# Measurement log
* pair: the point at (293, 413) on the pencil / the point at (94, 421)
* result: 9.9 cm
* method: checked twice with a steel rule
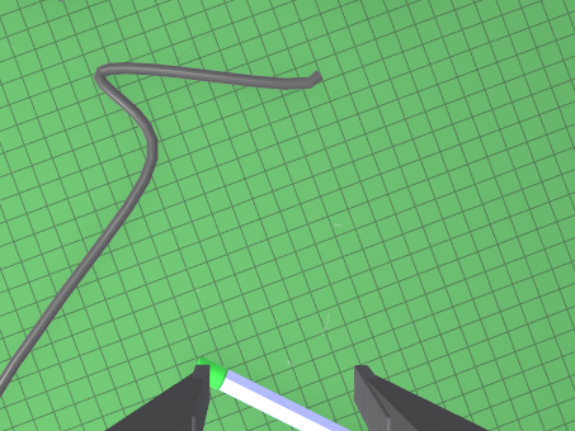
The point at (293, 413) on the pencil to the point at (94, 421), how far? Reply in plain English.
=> Straight line: 9.9 cm.
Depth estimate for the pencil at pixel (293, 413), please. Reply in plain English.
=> Depth: 21.2 cm.
